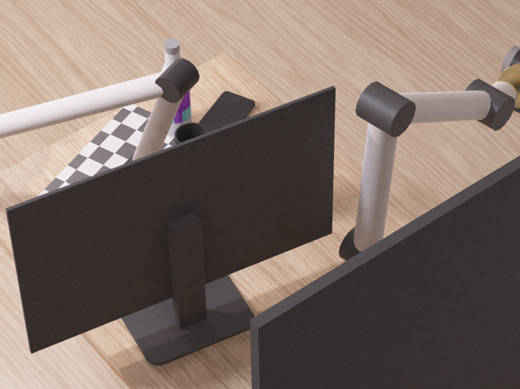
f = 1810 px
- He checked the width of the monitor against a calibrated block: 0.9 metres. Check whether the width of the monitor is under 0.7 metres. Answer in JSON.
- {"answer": false}
